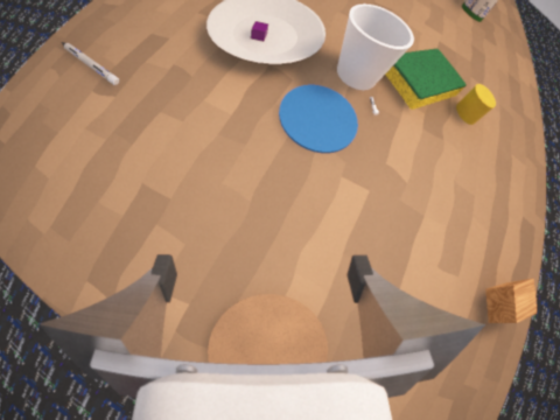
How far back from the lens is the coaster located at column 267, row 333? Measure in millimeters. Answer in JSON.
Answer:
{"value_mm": 235}
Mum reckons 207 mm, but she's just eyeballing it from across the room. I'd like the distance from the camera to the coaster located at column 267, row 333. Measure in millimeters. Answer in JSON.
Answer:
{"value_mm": 235}
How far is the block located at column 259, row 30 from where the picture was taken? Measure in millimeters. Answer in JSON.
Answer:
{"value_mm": 310}
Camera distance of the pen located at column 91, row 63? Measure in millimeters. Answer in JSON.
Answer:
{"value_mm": 280}
